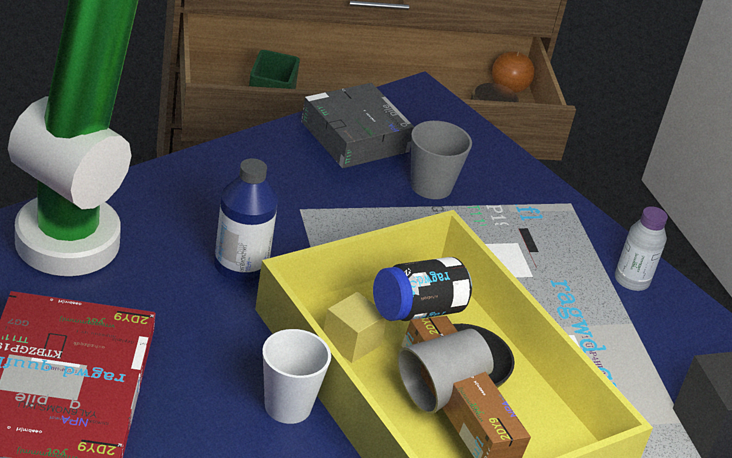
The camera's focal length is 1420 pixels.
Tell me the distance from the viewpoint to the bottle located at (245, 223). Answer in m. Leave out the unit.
1.61

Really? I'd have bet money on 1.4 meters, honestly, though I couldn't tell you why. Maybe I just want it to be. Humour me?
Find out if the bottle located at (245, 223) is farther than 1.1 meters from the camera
yes

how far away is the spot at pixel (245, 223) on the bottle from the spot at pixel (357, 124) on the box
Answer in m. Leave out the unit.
0.32

